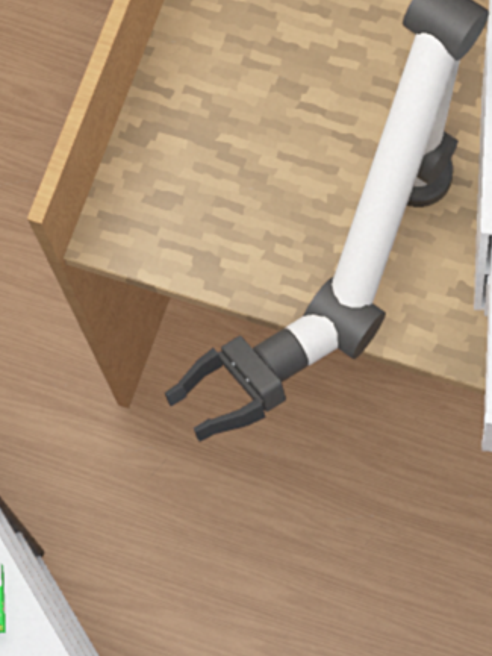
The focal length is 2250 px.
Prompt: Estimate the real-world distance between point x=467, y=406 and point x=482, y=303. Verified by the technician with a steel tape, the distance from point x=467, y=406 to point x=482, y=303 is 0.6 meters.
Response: 0.6 meters

